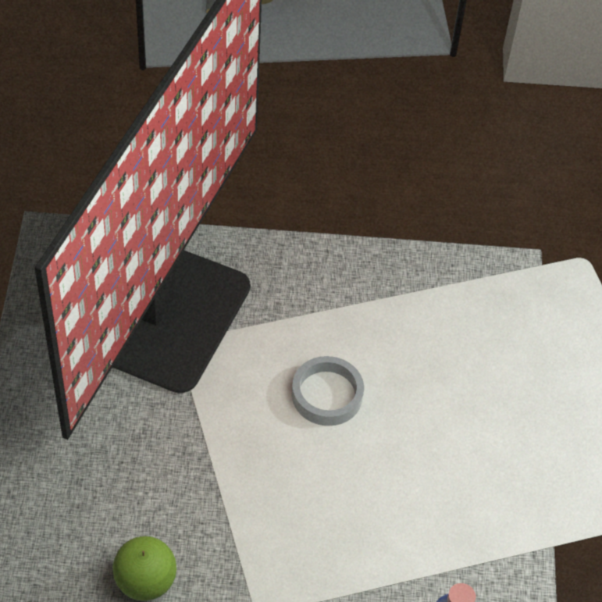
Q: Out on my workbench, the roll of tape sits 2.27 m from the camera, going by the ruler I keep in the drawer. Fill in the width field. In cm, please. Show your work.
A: Distance ~ 227.0 cm (given)
Opposite edges: (292, 391), (363, 391)
Size in the image = 363 - 292 = 71 px
Focal length ~ 1470 px
Actual size = distance * size in the image / focal length = 227.0 * 71 / 1470 = 11.0 cm
